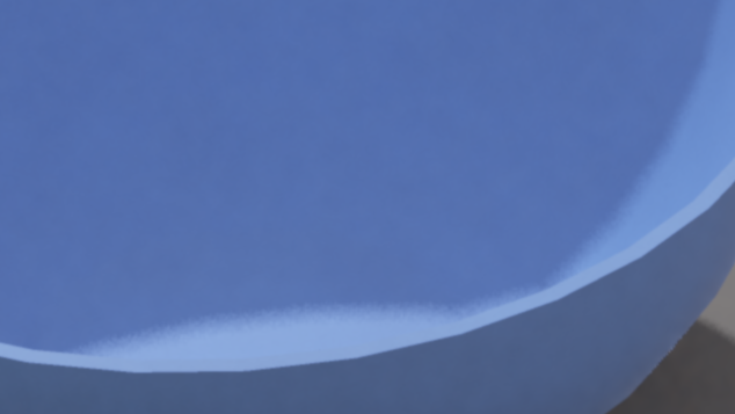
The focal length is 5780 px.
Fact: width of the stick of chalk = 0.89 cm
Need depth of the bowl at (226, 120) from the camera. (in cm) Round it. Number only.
102

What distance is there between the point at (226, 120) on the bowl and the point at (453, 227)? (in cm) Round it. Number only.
5

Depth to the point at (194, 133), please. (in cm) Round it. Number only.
102

